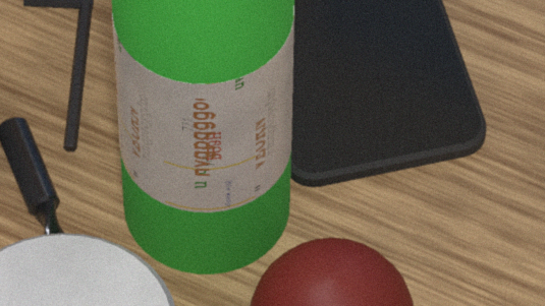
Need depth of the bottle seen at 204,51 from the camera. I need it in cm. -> 100.8 cm.
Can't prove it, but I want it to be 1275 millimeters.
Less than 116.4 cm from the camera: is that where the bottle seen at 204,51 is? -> Yes.
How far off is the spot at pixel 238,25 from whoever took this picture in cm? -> 100.3 cm.
